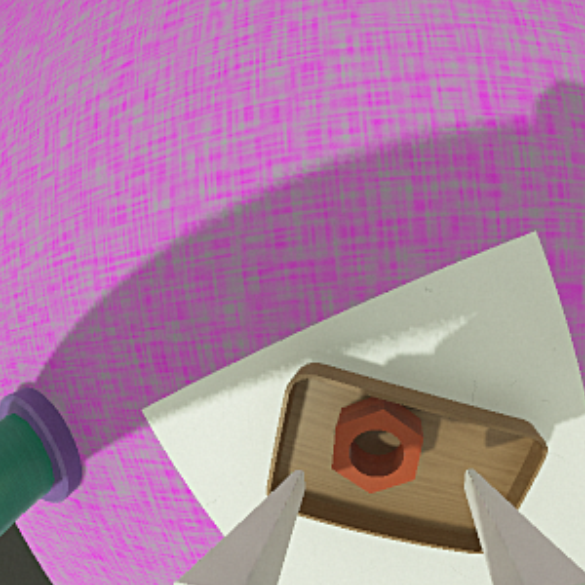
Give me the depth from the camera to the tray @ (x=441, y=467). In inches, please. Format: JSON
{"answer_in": 6.4}
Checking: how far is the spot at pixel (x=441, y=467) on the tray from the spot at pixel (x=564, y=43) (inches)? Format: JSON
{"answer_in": 9.2}
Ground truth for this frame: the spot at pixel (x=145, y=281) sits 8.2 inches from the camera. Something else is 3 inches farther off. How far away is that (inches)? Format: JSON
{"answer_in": 11.2}
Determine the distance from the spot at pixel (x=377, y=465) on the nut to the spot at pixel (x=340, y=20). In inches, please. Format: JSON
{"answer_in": 9.3}
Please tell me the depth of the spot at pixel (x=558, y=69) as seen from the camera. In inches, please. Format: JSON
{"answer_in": 5.5}
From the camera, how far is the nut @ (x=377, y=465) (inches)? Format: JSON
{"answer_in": 6.7}
